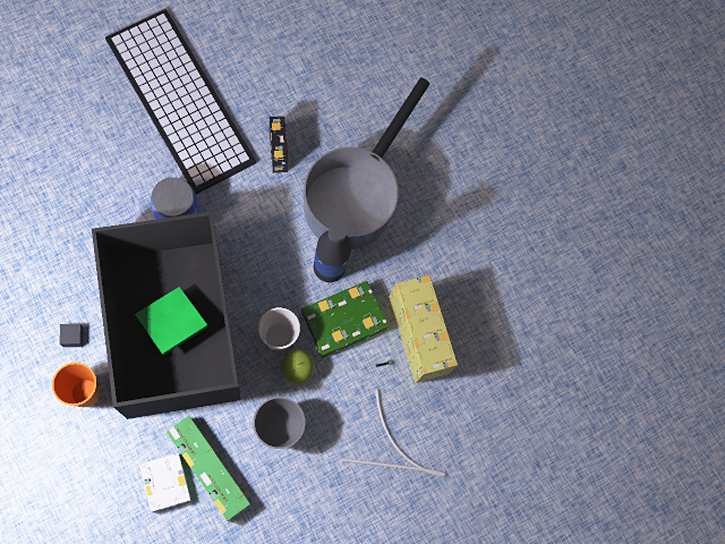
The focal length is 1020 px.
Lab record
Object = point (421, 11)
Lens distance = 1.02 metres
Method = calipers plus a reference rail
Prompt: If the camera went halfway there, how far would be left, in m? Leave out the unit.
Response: 0.51

